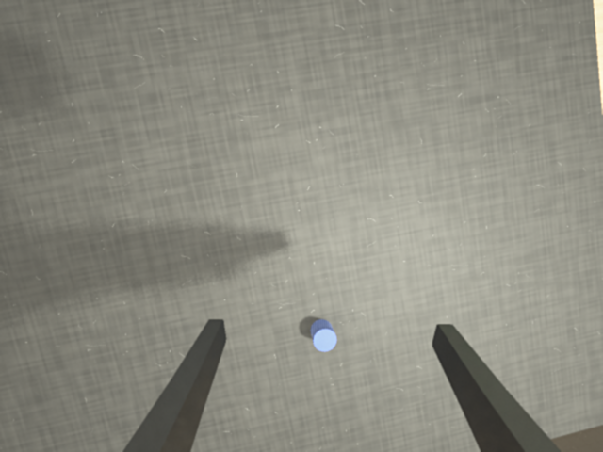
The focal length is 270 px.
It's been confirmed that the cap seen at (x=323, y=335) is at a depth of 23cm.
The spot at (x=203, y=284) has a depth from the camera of 23.7cm.
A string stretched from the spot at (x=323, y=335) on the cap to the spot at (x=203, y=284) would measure 11.4cm.
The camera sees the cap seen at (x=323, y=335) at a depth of 23cm.
